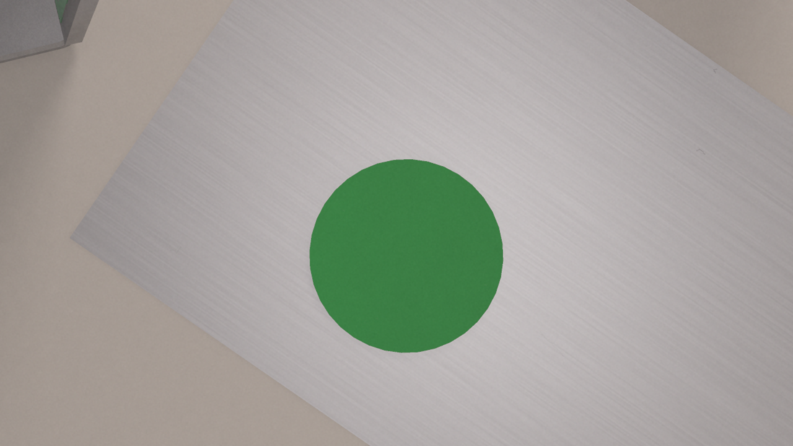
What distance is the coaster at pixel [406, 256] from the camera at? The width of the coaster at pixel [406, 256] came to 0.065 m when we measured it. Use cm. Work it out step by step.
True span ≈ 6.5 cm (your figure)
Endpoints: (310, 256), (502, 256)
Apparent span = 502 - 310 = 192 px
Focal length ≈ 1700 px
Distance = focal length · true span / apparent span = 1700 · 6.5 / 192 = 57.6 cm
